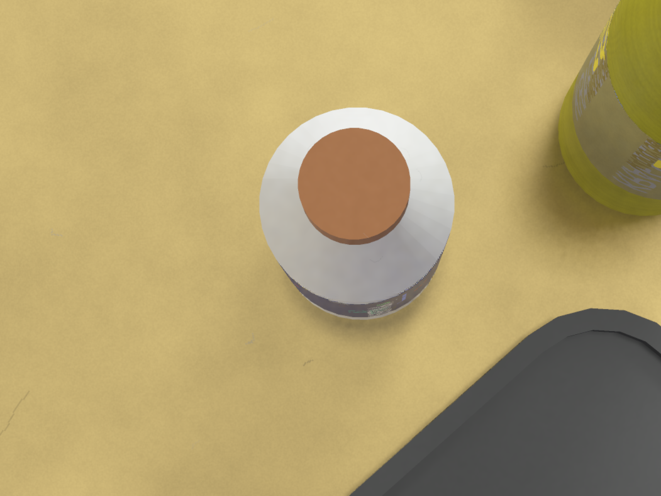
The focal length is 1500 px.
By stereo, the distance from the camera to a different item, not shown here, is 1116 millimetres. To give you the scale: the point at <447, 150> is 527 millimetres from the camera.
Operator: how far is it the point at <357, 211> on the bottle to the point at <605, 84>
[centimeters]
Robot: approx. 8.1 centimetres
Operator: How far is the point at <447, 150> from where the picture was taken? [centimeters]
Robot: 52.7 centimetres
